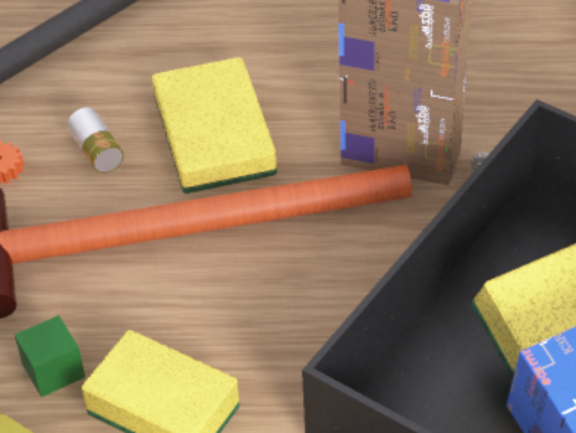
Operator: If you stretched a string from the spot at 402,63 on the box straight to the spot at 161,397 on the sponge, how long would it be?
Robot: Approximately 29.6 centimeters
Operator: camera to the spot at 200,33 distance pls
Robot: Approximately 138.1 centimeters
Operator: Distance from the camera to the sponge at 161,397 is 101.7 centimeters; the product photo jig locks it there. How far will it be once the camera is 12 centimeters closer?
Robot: 89.7 centimeters
